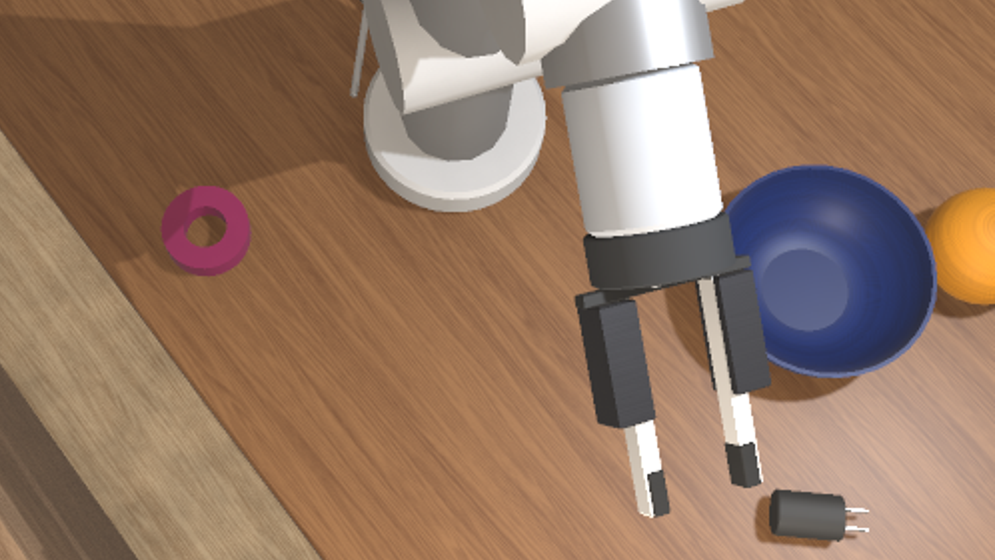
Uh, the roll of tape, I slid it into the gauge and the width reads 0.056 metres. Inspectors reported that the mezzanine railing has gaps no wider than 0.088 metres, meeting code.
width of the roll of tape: 0.056 metres
